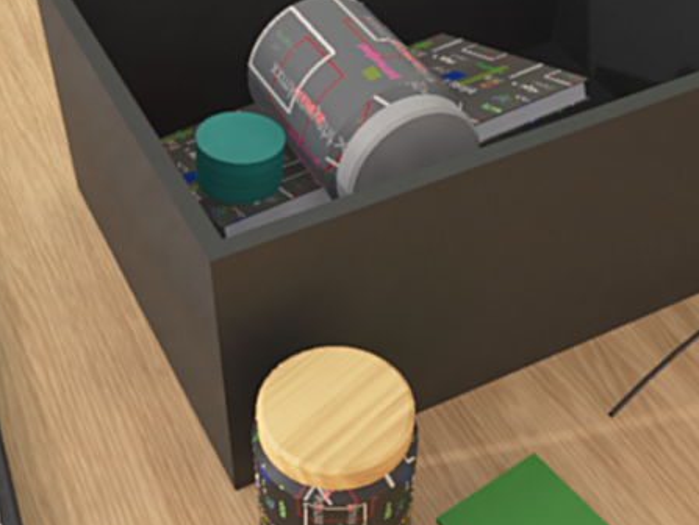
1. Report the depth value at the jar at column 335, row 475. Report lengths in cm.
Approximately 44.4 cm.
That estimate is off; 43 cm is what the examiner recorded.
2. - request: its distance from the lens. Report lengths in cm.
43 cm.
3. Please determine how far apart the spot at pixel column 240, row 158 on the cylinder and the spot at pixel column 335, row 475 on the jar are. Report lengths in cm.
Approximately 16.5 cm.
